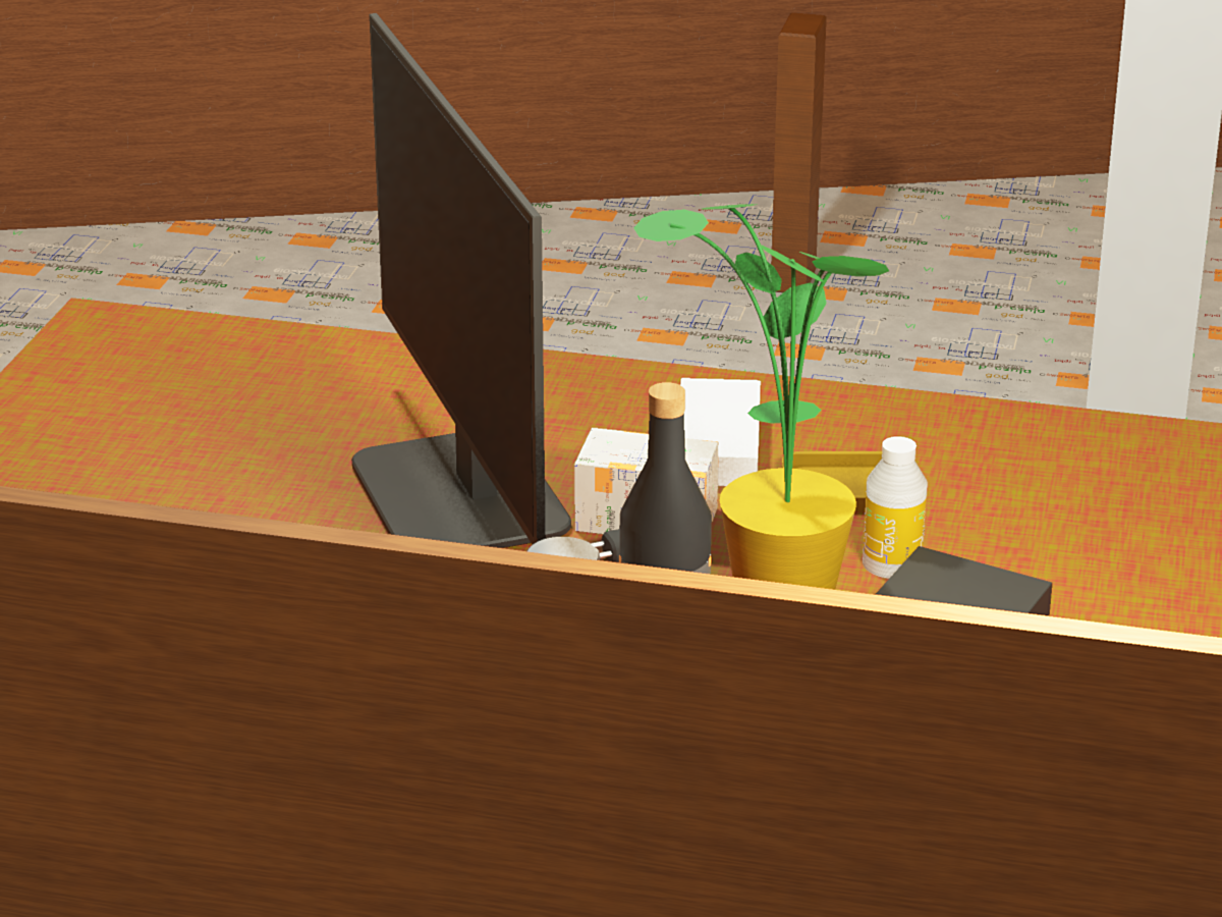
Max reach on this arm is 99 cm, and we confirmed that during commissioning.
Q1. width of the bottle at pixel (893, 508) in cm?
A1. around 5 cm

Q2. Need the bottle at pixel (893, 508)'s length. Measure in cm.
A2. around 13 cm

